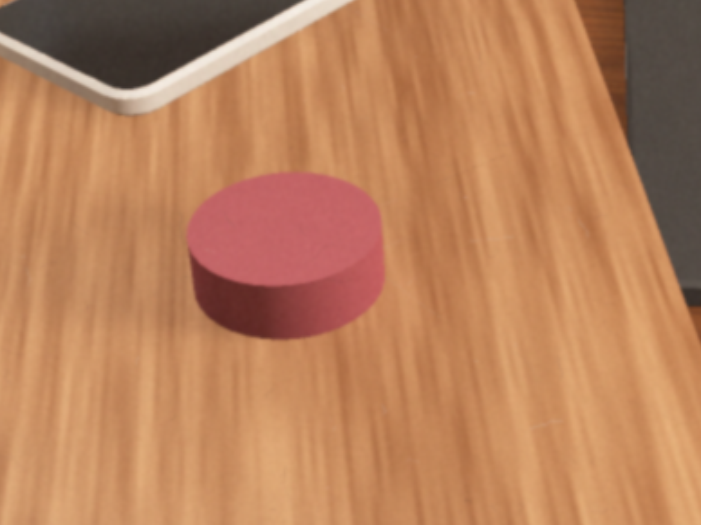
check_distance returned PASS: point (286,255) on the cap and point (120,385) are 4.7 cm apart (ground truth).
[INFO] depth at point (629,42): 78.6 cm
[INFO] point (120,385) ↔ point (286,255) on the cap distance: 4.7 cm
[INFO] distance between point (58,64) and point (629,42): 35.8 cm
